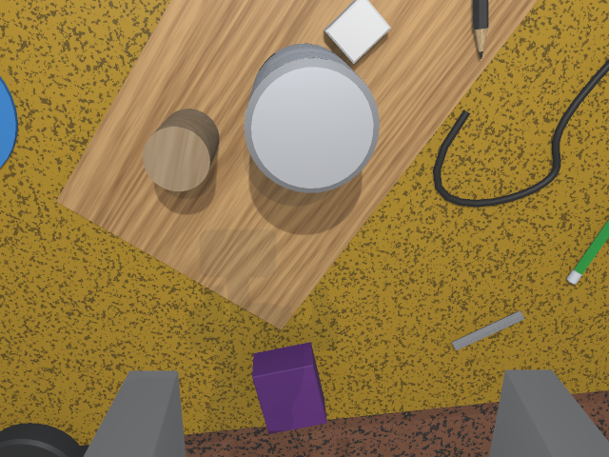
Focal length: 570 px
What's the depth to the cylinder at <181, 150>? 358 mm
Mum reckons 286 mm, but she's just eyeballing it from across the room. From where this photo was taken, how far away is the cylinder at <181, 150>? 358 mm
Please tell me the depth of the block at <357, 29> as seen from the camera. 377 mm
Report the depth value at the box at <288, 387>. 466 mm
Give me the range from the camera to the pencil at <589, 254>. 462 mm
